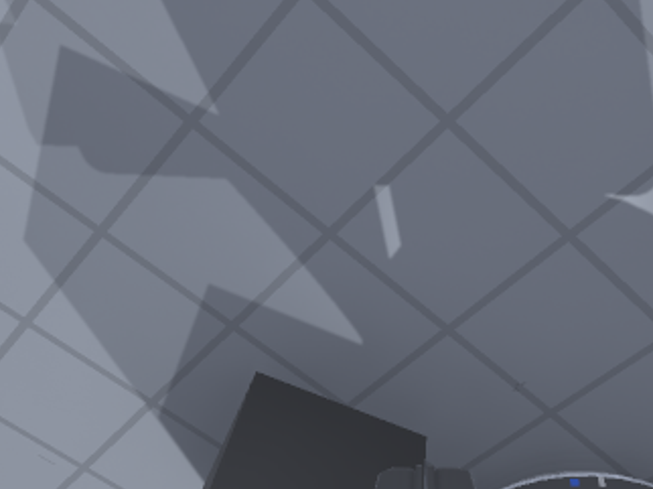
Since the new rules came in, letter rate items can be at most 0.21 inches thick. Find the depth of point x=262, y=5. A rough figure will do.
approximately 4 inches
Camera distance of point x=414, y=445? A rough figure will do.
approximately 6 inches
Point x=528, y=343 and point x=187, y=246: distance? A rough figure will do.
approximately 3 inches
